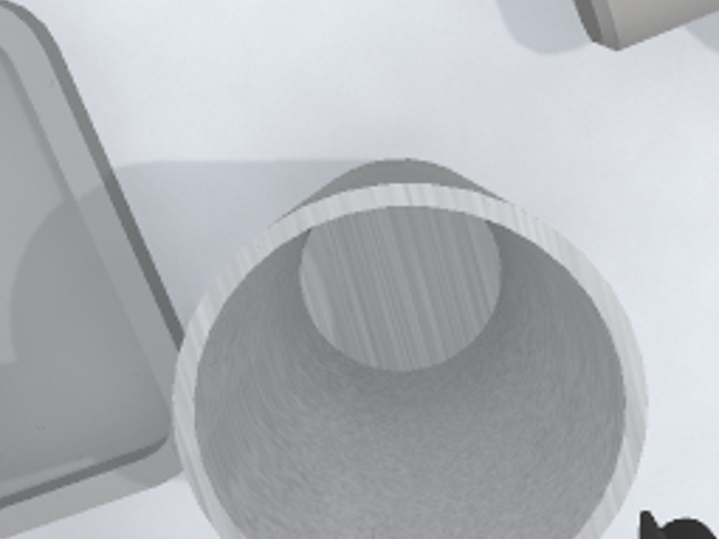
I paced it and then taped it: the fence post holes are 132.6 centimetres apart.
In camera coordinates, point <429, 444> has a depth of 21.5 centimetres.
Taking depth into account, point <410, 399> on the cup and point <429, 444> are 1.8 centimetres apart.
